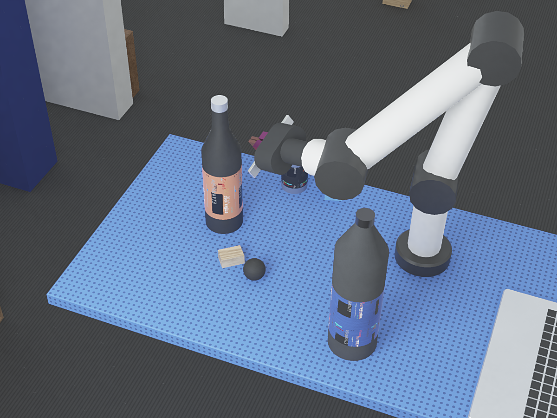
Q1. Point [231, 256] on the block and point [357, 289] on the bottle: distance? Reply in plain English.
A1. I'd say 0.35 m.

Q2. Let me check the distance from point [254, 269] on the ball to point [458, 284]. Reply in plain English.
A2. ~0.39 m

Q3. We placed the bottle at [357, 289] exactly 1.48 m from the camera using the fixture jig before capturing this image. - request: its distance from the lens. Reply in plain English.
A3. That's 1.48 m.

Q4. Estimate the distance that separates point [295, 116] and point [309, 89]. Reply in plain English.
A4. Straight line: 0.19 m.

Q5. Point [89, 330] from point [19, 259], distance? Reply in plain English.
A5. 0.42 m

